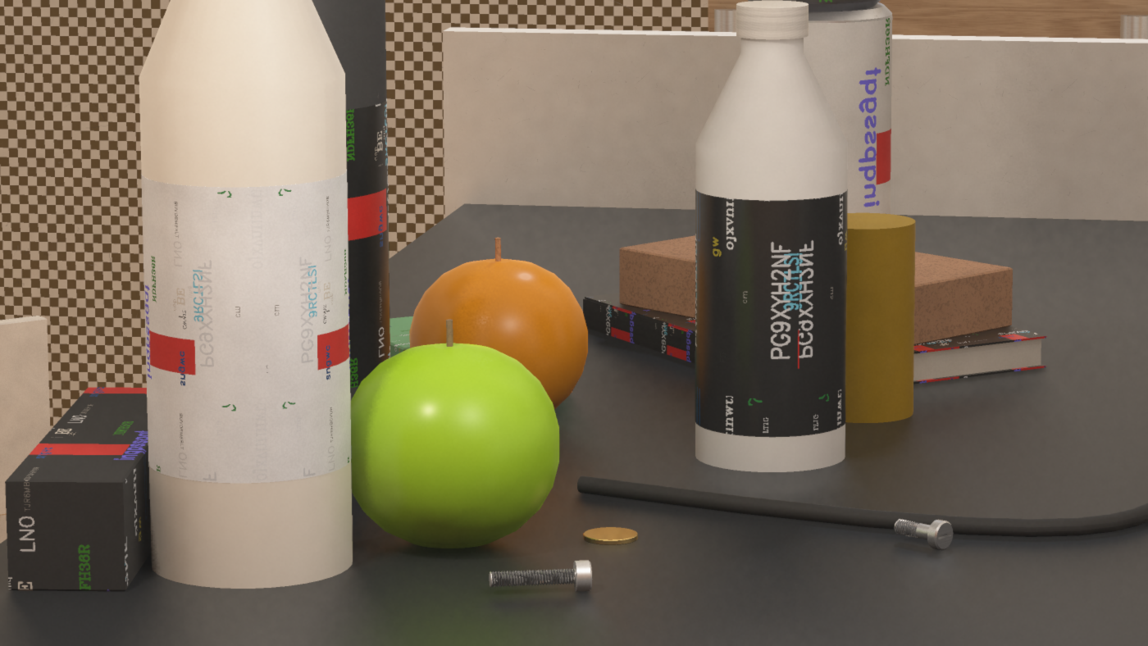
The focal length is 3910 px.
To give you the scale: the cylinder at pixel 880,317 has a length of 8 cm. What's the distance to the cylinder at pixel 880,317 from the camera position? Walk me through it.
True span = 8.0 cm (your figure)
Opposite edges: (879, 422), (881, 213)
Span in the image = √((881 − 879)² + (422 − 213)²) = 209 px
Depth = focal length × true span / span in the image = 3910 × 8.0 / 209 = 149.7 cm
